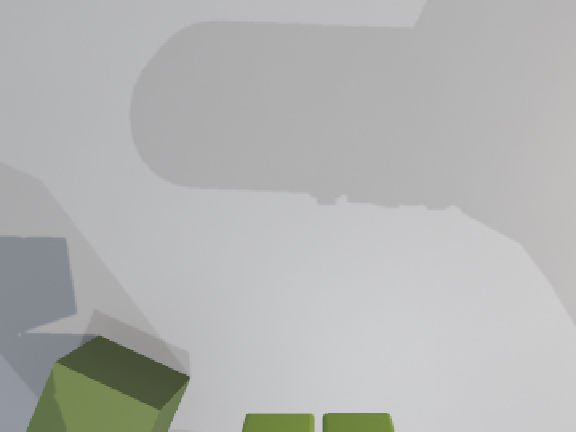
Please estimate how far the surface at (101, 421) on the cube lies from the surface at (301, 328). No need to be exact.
6 centimetres
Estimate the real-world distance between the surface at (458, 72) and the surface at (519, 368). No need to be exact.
8 centimetres
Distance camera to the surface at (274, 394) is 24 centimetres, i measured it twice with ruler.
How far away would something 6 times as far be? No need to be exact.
144 centimetres
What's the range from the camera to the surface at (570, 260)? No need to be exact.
22 centimetres
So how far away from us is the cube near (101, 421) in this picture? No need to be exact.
22 centimetres
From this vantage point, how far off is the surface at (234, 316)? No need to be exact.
24 centimetres
